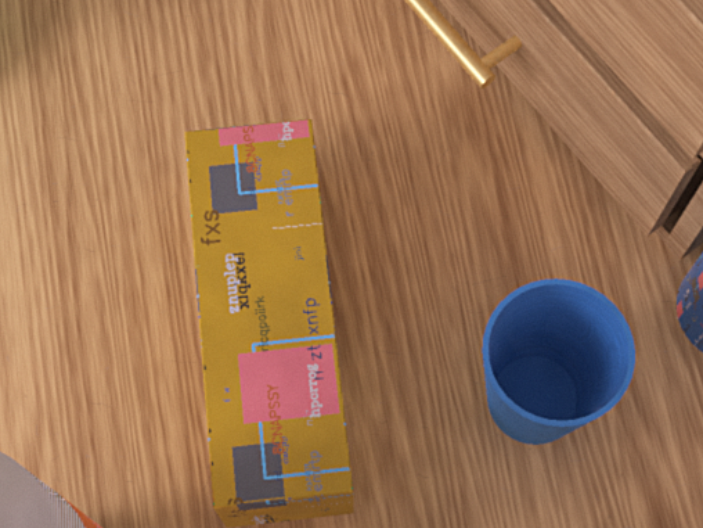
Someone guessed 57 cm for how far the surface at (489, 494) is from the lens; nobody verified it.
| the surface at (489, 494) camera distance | 74 cm |
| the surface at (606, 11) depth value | 66 cm |
